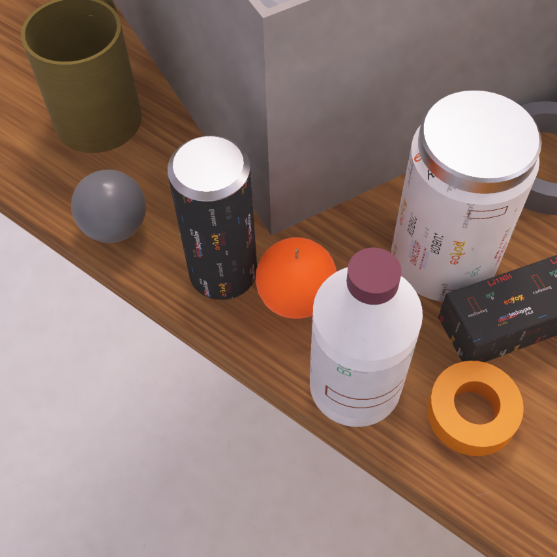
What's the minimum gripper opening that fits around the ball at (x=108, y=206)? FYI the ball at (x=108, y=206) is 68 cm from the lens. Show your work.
Depth = 68.0 cm, as given
Endpoints: (82, 179), (134, 232)
Span in the image = √((134 − 82)² + (232 − 179)²) = 74 px
Focal length ≈ 800 px
Actual span = depth × span in the image ÷ focal length = 68.0 × 74 ÷ 800 = 6.3 cm
